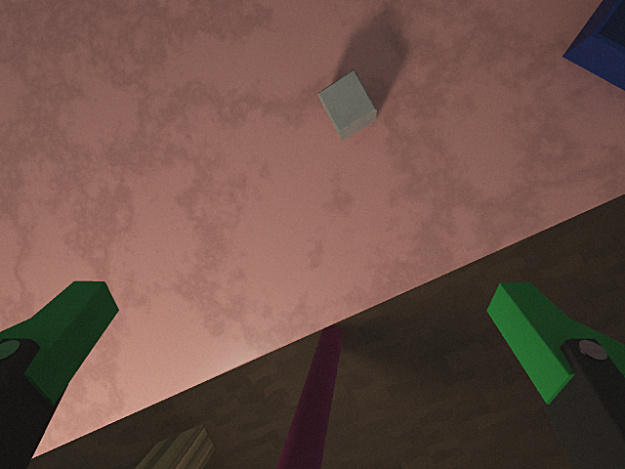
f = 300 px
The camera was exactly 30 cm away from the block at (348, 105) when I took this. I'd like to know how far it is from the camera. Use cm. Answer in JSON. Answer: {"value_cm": 30}
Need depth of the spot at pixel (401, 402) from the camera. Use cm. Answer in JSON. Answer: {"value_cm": 149.5}
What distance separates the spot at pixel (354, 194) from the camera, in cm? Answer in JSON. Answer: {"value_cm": 35.2}
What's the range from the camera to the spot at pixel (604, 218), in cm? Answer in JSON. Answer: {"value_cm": 125.9}
